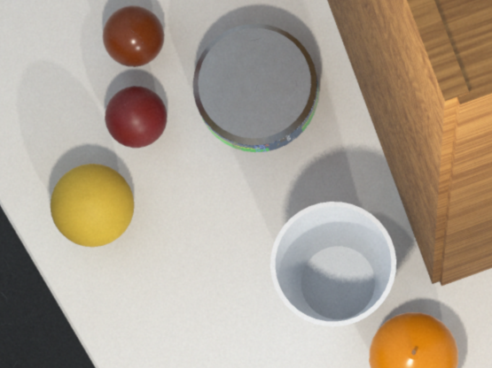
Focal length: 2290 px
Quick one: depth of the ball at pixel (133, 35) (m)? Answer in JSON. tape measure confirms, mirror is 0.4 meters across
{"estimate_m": 1.56}
